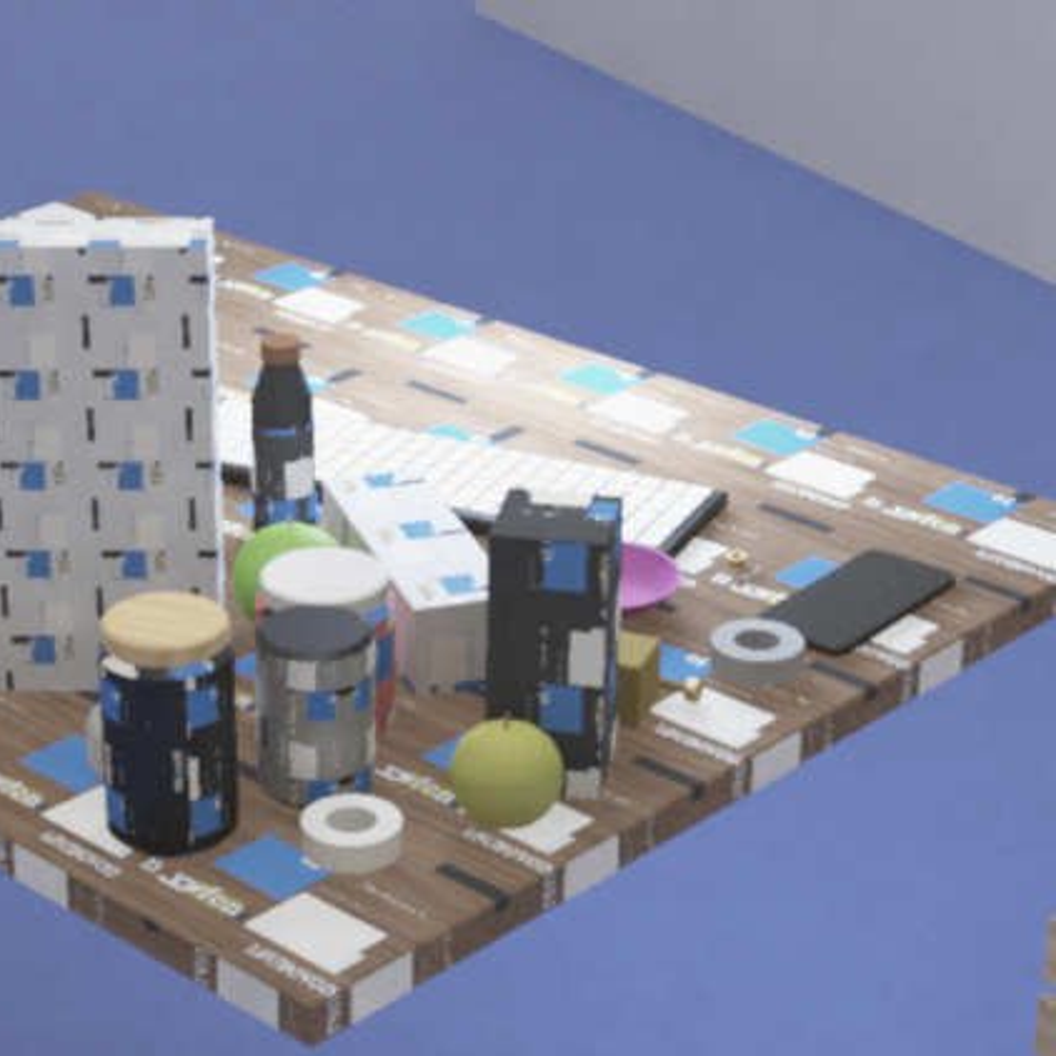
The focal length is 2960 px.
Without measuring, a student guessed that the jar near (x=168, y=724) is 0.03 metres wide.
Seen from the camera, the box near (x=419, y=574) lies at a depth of 1.98 metres.
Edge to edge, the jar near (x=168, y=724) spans 0.08 metres.
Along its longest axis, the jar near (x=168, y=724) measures 0.16 metres.
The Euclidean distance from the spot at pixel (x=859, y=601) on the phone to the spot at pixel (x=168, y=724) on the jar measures 0.57 metres.
